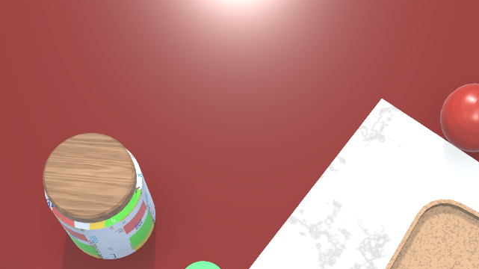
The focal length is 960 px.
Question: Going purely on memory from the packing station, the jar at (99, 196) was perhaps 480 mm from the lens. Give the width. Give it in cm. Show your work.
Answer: Depth ≈ 79.0 cm
Opposite edges: (60, 222), (140, 169)
Apparent size = √((140 - 60)² + (222 - 169)²) = 96 px
Physical size = depth · apparent size / focal length = 79.0 · 96 / 960 = 7.9 cm
